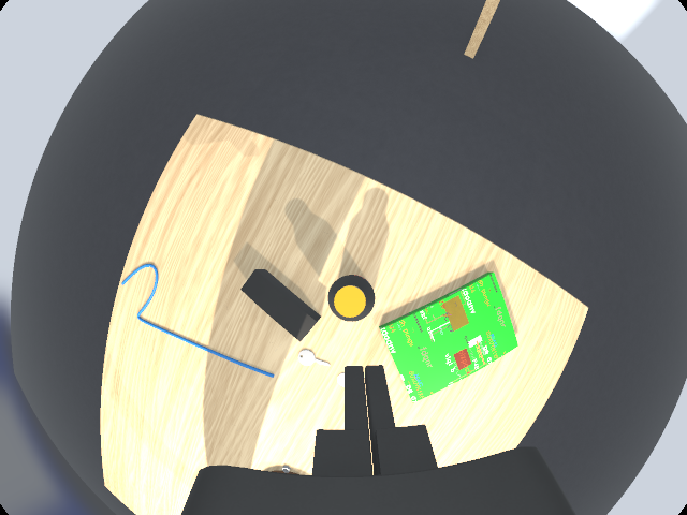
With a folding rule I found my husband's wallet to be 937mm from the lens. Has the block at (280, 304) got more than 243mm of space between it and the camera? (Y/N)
Y

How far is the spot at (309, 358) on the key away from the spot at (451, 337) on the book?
around 200mm

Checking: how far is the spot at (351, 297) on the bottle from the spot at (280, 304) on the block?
around 118mm

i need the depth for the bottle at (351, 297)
around 246mm

